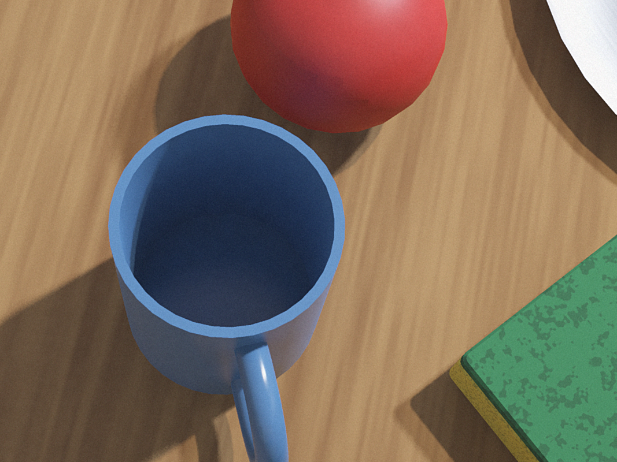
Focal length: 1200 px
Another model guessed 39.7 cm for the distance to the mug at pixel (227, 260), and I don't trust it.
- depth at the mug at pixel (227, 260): 42 cm.
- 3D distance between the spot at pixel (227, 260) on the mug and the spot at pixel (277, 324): 9.1 cm.
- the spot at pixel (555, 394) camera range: 39.2 cm.
